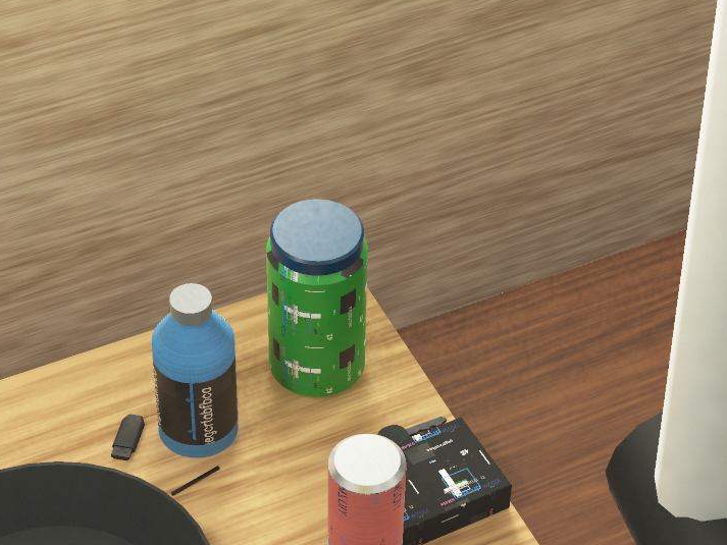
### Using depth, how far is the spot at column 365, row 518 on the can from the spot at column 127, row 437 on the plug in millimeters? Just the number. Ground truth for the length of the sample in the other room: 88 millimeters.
253

